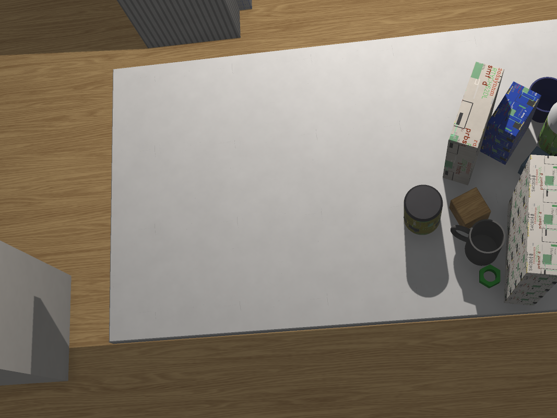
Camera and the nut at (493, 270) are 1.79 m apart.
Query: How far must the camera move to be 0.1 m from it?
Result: 1.69 m
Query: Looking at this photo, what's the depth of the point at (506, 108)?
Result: 1.72 m
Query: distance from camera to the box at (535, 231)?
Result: 1.48 m
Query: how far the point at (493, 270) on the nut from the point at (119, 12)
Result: 2.29 m
